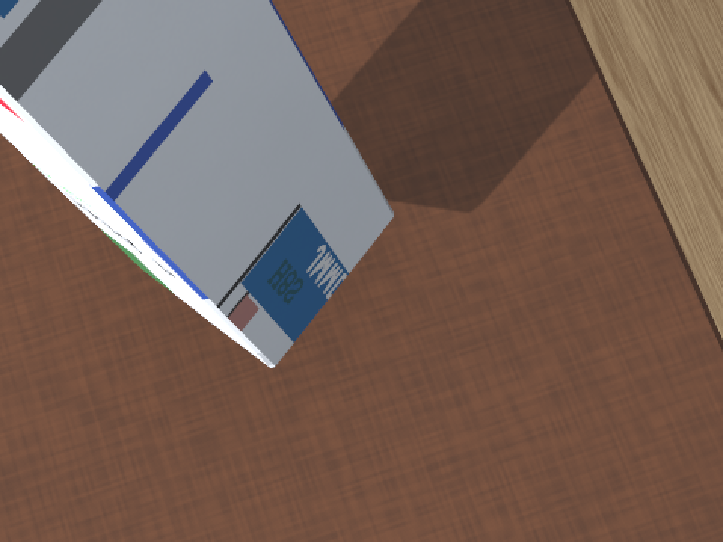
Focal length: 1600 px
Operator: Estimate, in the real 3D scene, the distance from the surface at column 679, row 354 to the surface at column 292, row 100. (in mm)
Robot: 133 mm
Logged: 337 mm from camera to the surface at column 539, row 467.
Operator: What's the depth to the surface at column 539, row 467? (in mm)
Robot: 337 mm
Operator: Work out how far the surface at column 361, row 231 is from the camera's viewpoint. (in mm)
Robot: 309 mm
